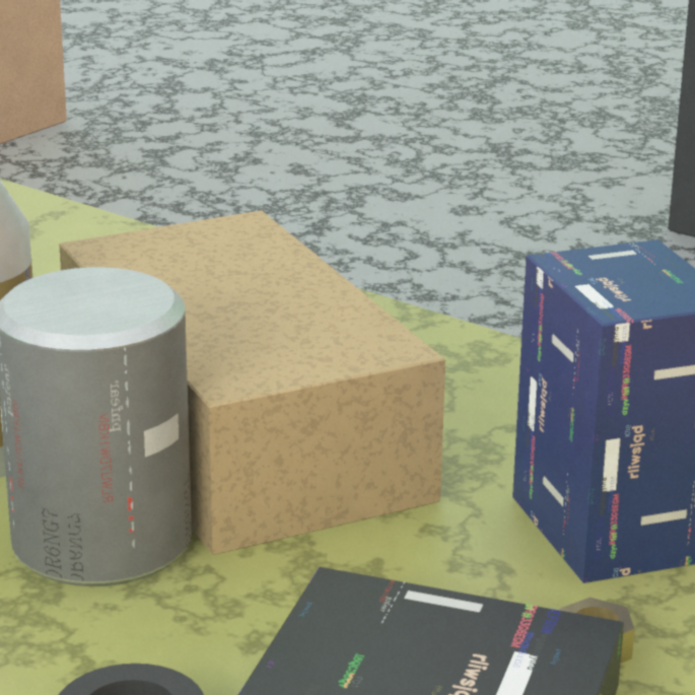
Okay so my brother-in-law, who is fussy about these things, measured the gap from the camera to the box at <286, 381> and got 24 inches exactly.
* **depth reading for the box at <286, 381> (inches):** 24
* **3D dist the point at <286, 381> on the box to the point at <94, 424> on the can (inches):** 2.8
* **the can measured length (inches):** 4
